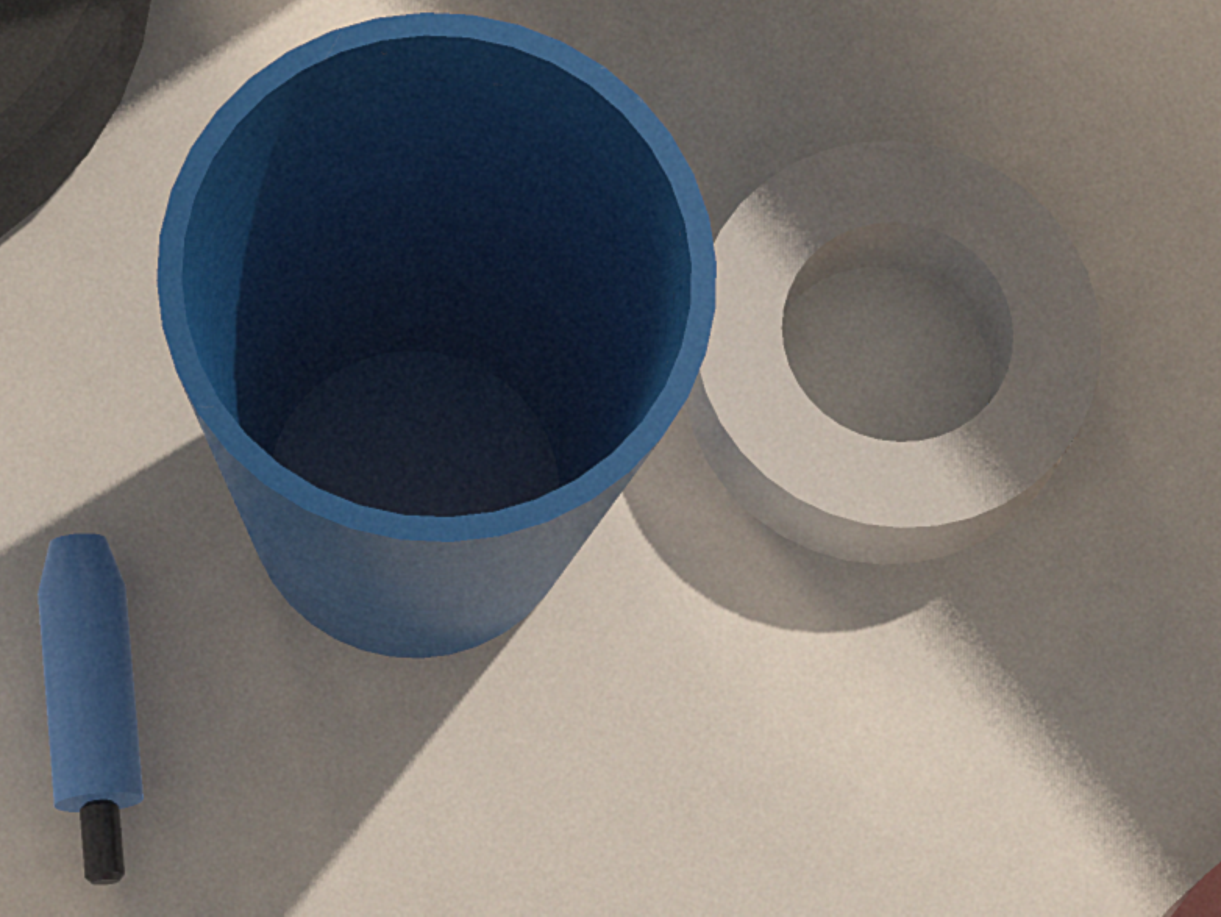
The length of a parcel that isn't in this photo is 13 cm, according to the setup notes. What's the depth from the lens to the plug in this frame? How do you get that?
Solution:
Real span ≈ 4.8 cm
Edges: (78, 535), (105, 883)
Span in pixels = √((105 - 78)² + (883 - 535)²) = 349 px
Focal length ≈ 4210 px
Depth = focal length · real span / span in pixels = 4210 · 4.8 / 349 = 57.9 cm
